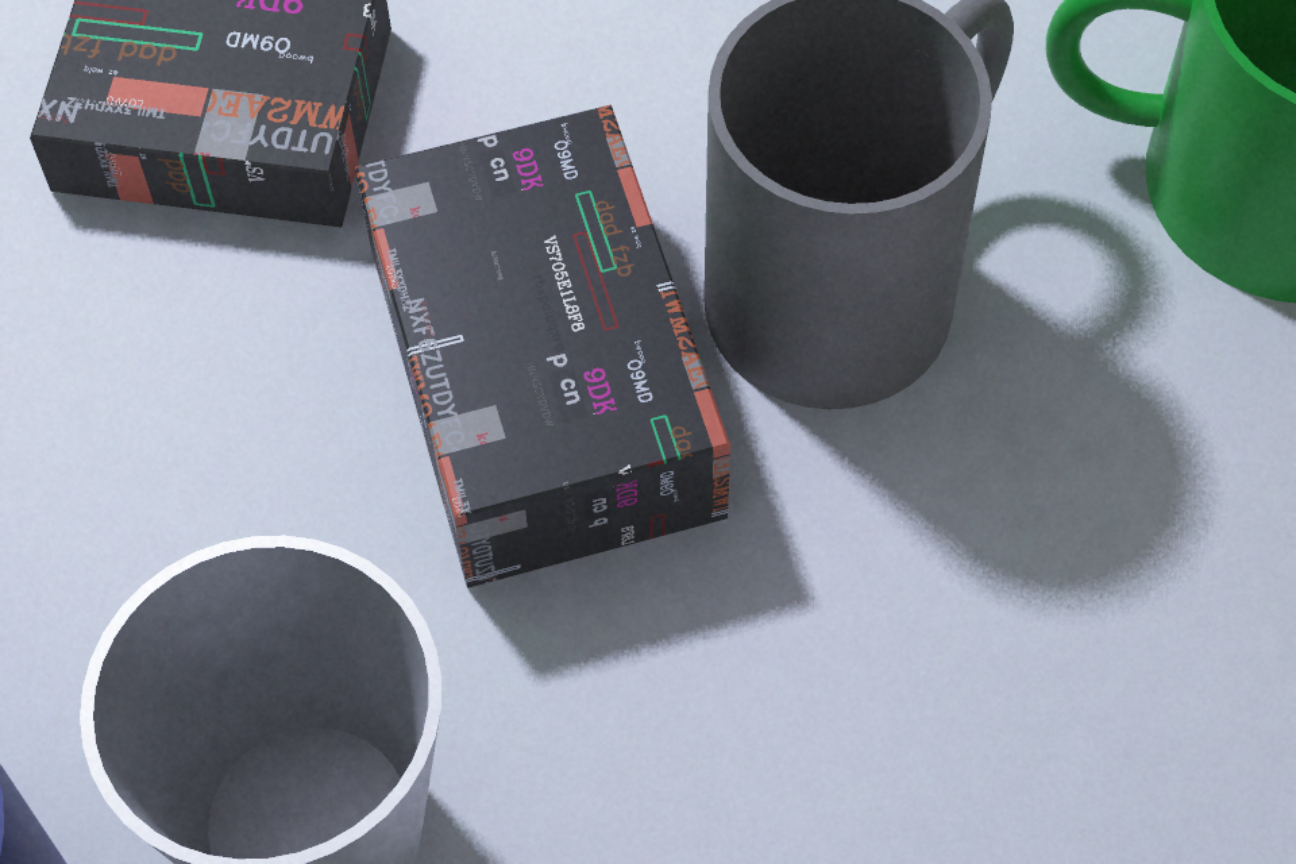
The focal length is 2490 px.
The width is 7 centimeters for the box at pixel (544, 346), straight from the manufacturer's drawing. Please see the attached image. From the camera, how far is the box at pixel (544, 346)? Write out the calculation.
True size = 7.0 cm (as stated)
Opposite edges: (408, 380), (679, 303)
Size in pixels = √((679 − 408)² + (380 − 303)²) = 282 px
Distance = focal length × true size / size in pixels = 2490 × 7.0 / 282 = 61.8 cm
